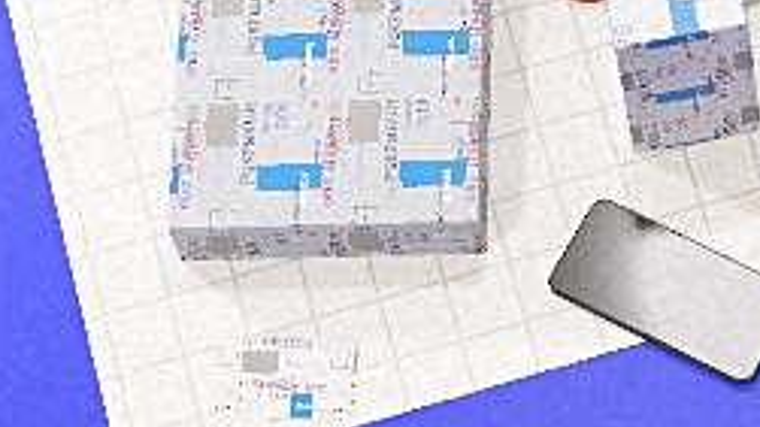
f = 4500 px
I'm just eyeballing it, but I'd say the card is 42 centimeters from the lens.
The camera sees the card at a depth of 280 centimeters.
